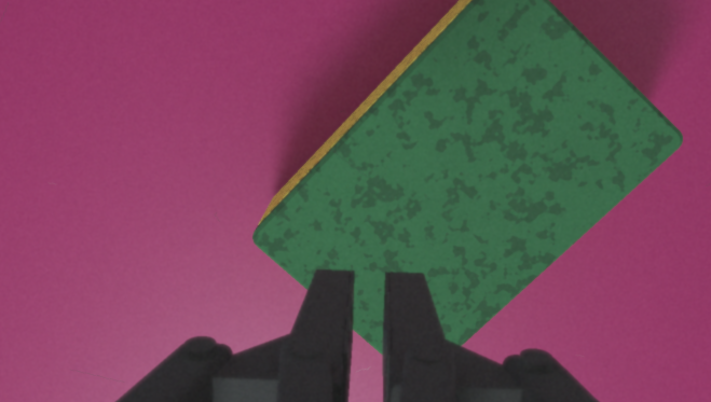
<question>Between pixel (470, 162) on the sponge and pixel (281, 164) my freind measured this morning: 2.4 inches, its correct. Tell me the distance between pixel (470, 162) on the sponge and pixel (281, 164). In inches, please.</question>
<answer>Straight line: 2.4 inches.</answer>
